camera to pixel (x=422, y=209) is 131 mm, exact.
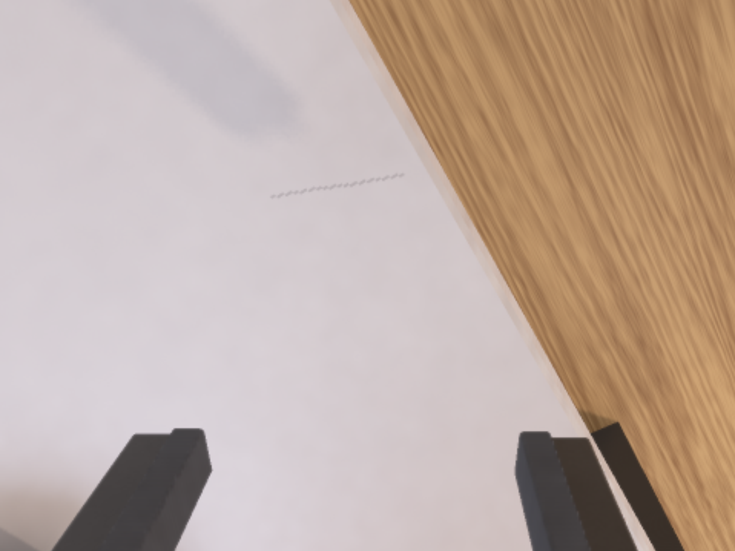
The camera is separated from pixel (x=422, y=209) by 131 mm.
